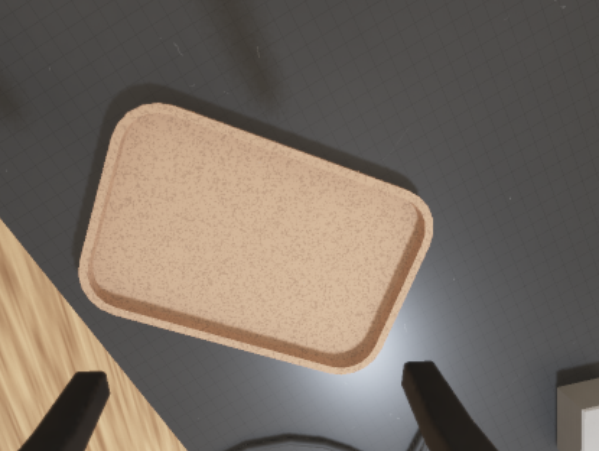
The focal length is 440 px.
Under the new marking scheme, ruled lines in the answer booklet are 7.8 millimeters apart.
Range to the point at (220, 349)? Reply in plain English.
The camera is 244 millimeters from the point at (220, 349).
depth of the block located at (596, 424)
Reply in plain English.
Depth: 262 millimeters.
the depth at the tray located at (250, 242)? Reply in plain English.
The camera is 227 millimeters from the tray located at (250, 242).
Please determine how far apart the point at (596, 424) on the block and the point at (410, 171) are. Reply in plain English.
approx 188 millimeters
